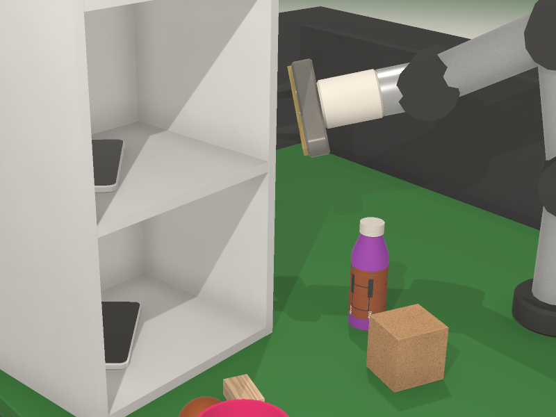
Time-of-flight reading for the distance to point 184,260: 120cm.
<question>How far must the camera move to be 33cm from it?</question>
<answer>87cm</answer>
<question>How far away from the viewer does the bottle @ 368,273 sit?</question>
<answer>around 113cm</answer>
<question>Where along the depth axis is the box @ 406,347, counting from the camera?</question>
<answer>around 101cm</answer>
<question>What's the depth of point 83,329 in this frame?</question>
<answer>around 92cm</answer>
